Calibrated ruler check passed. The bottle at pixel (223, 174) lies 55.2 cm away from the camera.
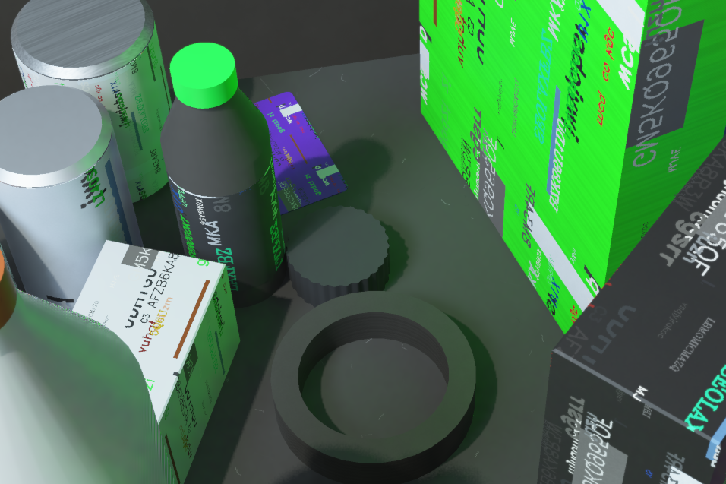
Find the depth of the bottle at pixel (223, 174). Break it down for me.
Depth = 55.2 cm (from the question)
No estimate is needed, so the answer is 55.2 cm.
